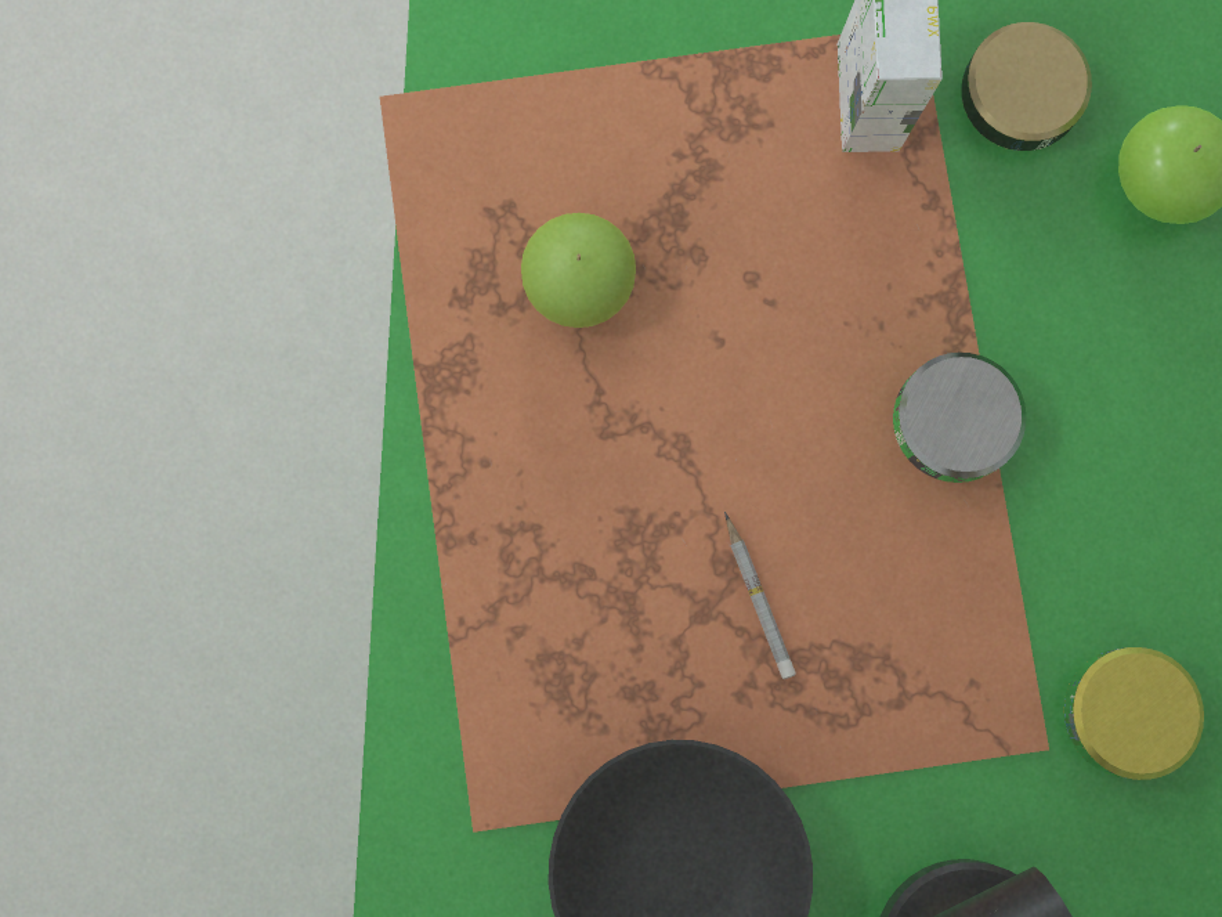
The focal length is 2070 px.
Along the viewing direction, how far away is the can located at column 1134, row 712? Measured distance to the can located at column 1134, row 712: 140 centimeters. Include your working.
Distance = 140.0 cm (your figure)
No estimate is needed, so the answer is 140.0 cm.
